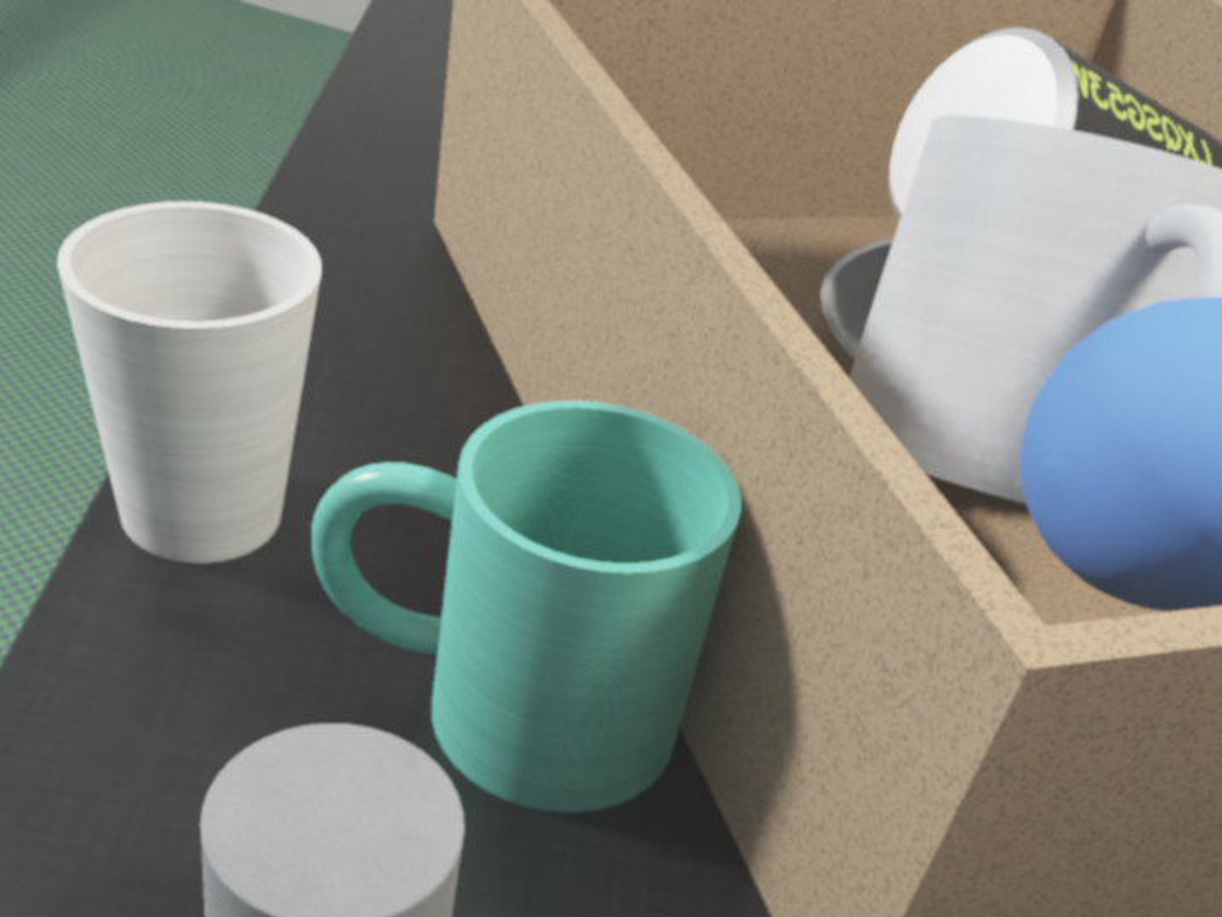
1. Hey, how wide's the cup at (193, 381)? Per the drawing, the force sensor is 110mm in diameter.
60mm.
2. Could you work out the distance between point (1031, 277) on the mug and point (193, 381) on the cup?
216mm.
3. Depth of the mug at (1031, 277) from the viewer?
354mm.
